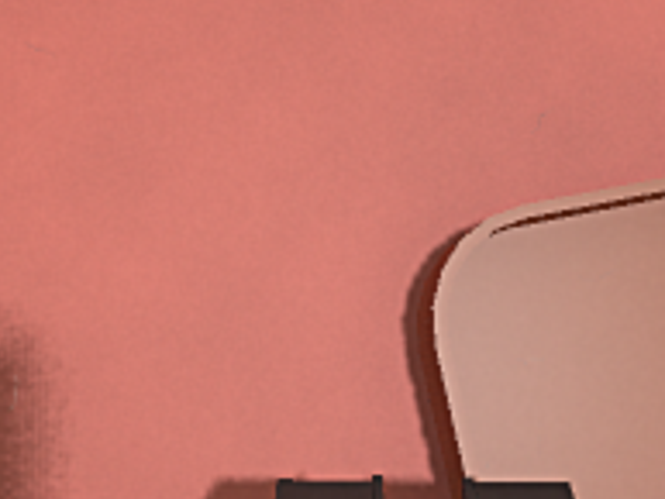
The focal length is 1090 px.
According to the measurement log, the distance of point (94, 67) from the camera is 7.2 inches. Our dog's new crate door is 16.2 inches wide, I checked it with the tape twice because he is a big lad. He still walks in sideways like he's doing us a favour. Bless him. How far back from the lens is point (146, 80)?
7.2 inches.
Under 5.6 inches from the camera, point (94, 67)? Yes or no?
No.
